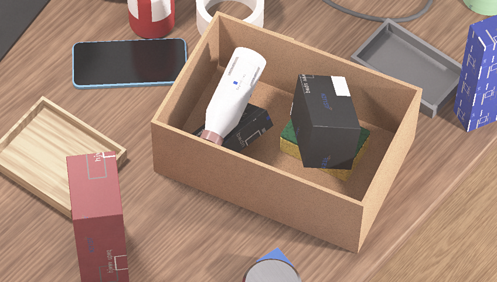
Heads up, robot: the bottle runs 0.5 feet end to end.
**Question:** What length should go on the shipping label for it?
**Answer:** 0.5 feet

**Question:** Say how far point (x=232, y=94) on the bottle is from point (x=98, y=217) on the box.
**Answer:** 1 foot

